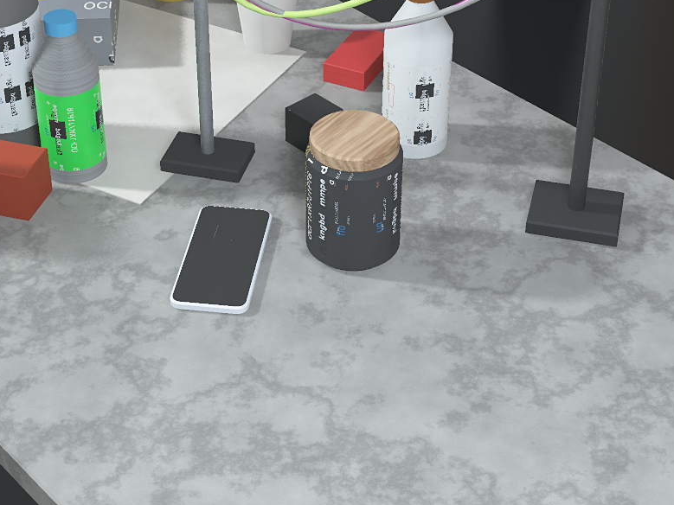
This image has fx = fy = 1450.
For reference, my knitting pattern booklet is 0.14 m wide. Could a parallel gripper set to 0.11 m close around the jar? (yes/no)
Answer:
yes
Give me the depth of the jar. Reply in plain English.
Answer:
The distance from the camera to the jar is 1.24 m.
